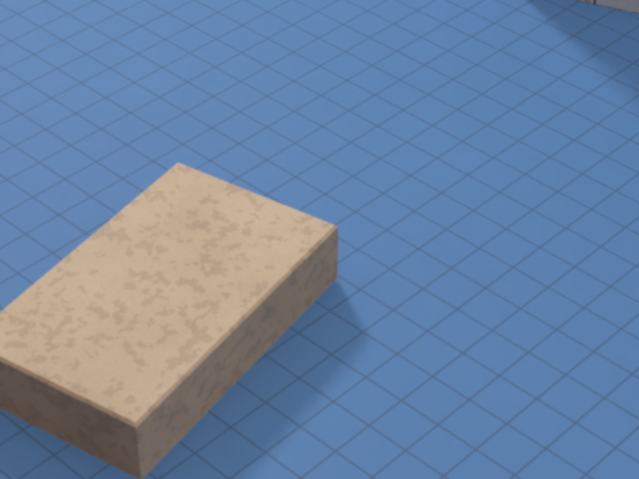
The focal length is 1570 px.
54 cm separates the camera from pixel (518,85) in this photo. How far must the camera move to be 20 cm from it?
34 cm
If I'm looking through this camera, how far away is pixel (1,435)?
around 41.1 cm
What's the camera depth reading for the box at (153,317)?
around 41.6 cm
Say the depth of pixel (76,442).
around 40.6 cm
